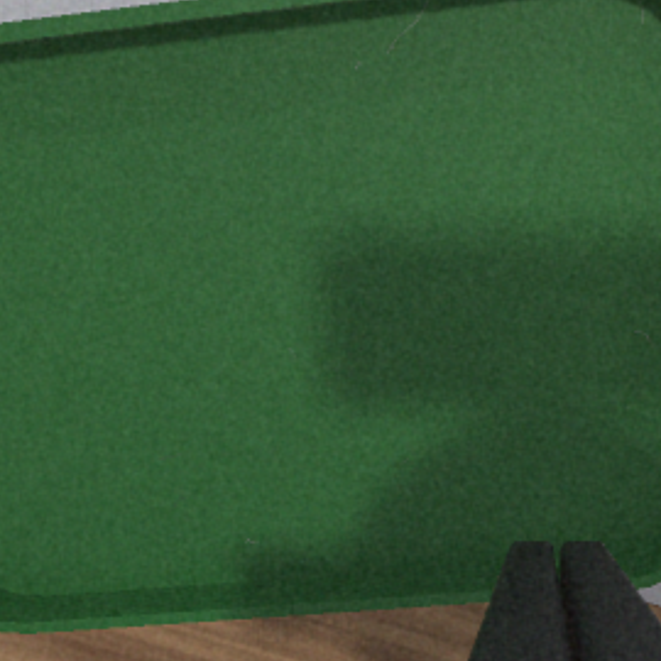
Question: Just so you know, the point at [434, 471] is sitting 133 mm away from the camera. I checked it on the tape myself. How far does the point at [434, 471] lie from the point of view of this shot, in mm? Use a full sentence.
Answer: The scene depth at the point at [434, 471] is 133 mm.

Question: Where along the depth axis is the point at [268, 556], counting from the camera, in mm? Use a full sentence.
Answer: The depth of the point at [268, 556] is 144 mm.

